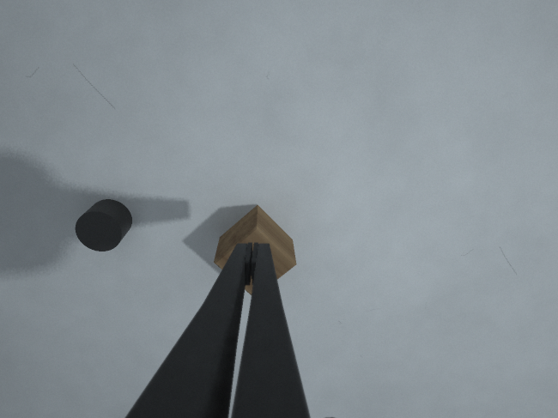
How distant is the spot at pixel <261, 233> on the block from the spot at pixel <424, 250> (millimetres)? approximately 100 mm
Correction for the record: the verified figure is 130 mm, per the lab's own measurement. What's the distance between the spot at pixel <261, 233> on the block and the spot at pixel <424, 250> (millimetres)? 130 mm
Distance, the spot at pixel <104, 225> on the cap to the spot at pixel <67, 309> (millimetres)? approximately 94 mm
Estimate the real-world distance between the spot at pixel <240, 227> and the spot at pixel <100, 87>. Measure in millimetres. approximately 119 mm
